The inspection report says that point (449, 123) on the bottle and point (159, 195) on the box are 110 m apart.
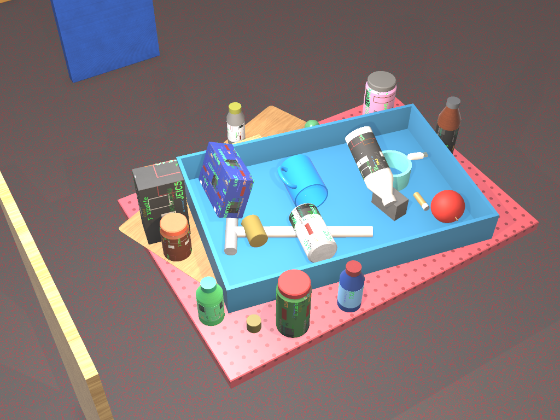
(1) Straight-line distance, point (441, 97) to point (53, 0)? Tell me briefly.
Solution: Around 1.68 m.
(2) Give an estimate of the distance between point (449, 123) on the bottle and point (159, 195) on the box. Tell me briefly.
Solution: 110 m can't be right. It looks like about 0.69 m.
